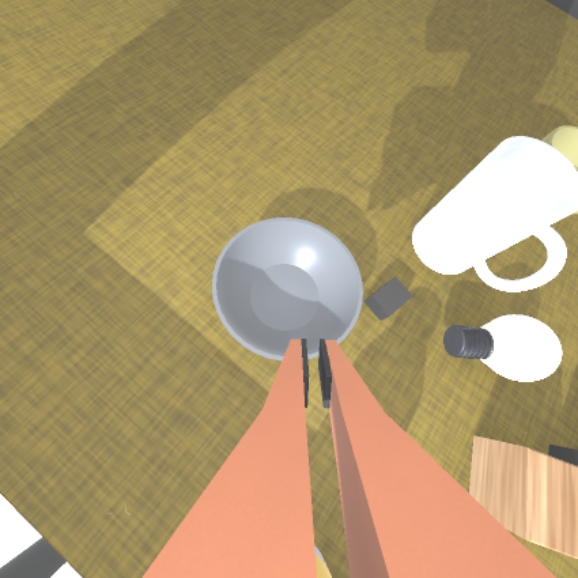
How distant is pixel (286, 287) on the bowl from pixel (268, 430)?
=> Approx. 175 mm
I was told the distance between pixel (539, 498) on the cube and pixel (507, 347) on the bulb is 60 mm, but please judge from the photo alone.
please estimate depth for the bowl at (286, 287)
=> Approx. 245 mm
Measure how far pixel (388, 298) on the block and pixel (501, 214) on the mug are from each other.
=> Approx. 99 mm
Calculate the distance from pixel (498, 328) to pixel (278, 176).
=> Approx. 238 mm
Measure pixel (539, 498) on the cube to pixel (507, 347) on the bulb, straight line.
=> Approx. 93 mm
